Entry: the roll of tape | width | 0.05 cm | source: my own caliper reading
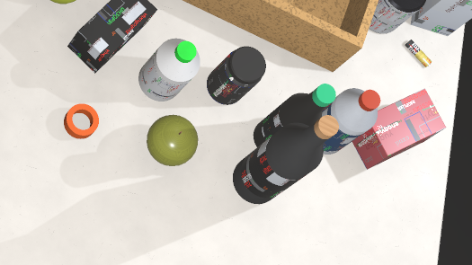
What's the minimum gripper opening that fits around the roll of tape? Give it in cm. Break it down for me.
0.05 cm can't be right, so I'll go by the picture.
Depth ≈ 240.5 cm
Endpoints: (69, 133), (93, 108)
Size in the image = √((93 − 69)² + (133 − 108)²) = 35 px
Focal length ≈ 1610 px
Physical size = depth × size in the image ÷ focal length = 240.5 × 35 ÷ 1610 = 5.2 cm
